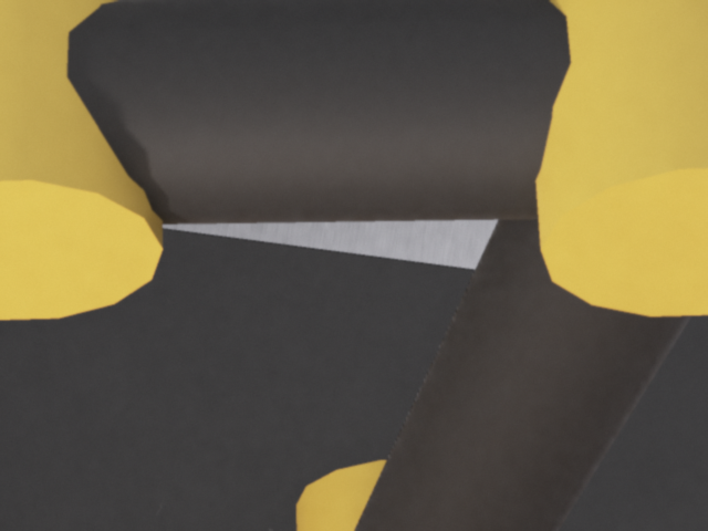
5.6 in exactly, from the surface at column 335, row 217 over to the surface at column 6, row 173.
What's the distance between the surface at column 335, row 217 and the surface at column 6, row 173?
5.6 in
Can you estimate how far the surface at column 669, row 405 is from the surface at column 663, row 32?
approx. 30.8 in
